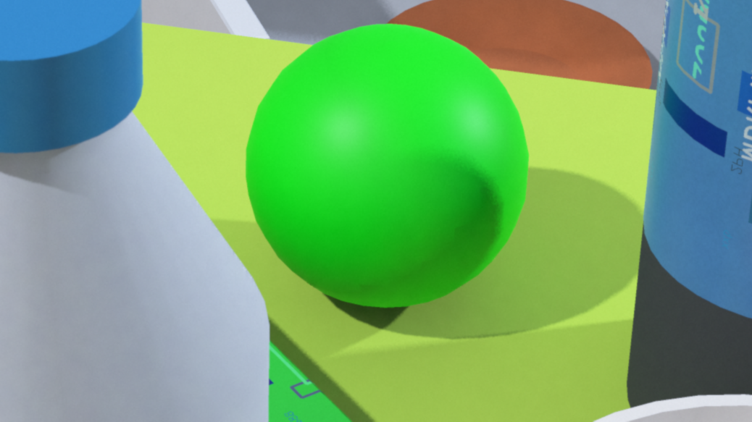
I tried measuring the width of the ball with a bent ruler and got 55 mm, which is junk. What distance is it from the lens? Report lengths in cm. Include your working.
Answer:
Real span ≈ 5.6 cm
Opposite edges: (245, 165), (527, 165)
Span in the image = 527 - 245 = 282 px
Focal length ≈ 2780 px
Depth = focal length · real span / span in the image = 2780 · 5.6 / 282 = 55.2 cm
